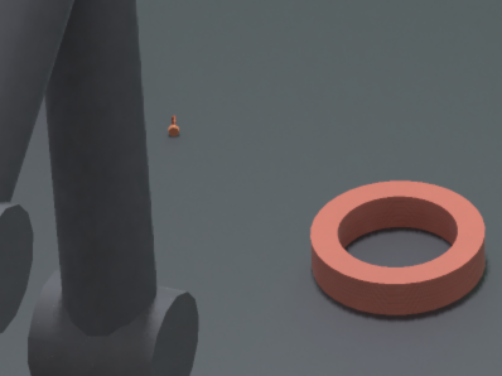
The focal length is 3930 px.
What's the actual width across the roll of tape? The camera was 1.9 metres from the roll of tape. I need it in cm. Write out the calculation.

Distance ≈ 190.0 cm (your figure)
Endpoints: (312, 252), (483, 243)
Apparent size = √((483 - 312)² + (252 - 243)²) = 171 px
Real size = distance × apparent size / focal length = 190.0 × 171 / 3930 = 8.3 cm
